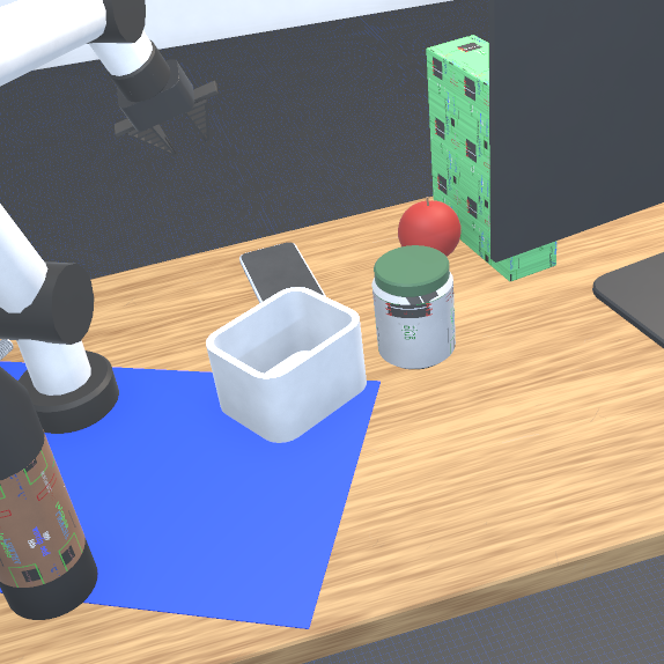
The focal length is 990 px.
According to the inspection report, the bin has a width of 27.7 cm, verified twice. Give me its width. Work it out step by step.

Real span ≈ 27.7 cm (given)
No estimate is needed, so the answer is 27.7 cm.
